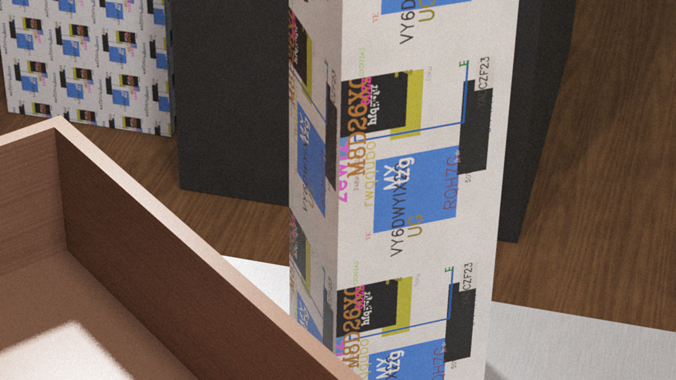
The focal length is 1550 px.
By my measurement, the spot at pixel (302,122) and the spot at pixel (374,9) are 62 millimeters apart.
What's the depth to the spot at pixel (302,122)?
458 millimeters
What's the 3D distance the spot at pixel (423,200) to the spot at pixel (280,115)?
1239 millimeters
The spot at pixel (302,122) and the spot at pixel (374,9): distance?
62 millimeters
